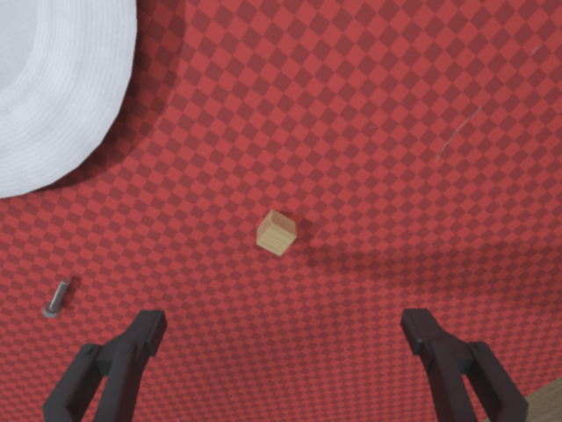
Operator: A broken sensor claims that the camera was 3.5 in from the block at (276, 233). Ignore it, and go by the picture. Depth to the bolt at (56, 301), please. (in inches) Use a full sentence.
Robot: Measured from the camera, the bolt at (56, 301) is 9.1 in away.
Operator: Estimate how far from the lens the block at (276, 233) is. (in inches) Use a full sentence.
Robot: In camera coordinates, the block at (276, 233) has a depth of 7.7 in.
